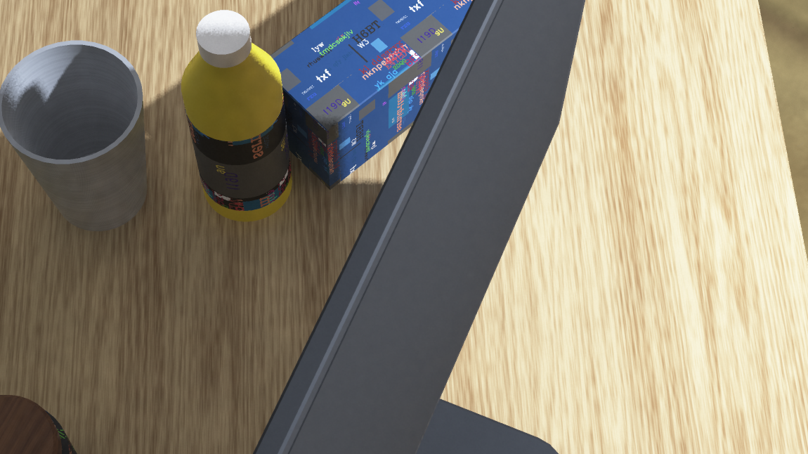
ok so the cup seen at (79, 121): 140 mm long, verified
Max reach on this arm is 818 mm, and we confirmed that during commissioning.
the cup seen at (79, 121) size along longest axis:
140 mm
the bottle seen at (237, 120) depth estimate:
959 mm
